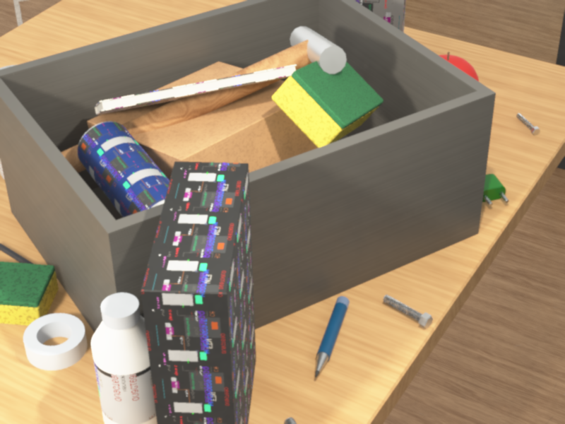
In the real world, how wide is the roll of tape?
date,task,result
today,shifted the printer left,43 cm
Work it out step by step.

Depth ≈ 96.7 cm
Opposite edges: (26, 348), (85, 335)
Size in the image = sqrt((85 - 26)^2 + (348 - 335)^2) = 60 px
Focal length ≈ 1070 px
Real size = depth * size in the image / focal length = 96.7 * 60 / 1070 = 5.4 cm
